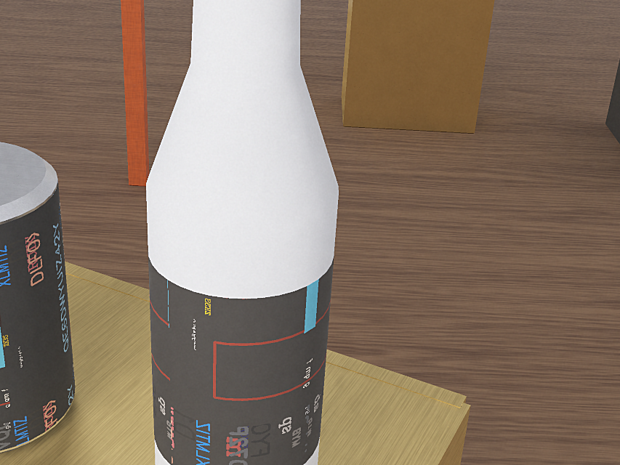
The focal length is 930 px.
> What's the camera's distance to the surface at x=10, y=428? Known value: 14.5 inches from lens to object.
14.5 inches
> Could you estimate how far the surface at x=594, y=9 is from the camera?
approx. 172.6 inches
